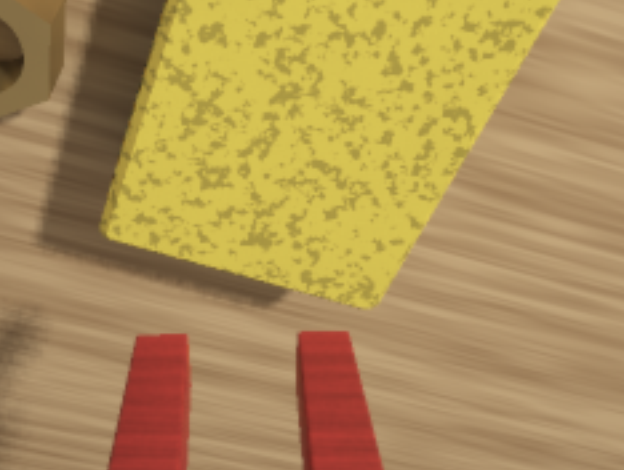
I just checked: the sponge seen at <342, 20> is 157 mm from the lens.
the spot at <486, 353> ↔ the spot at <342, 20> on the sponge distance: 141 mm
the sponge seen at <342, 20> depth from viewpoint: 157 mm
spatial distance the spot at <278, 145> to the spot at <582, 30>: 80 mm
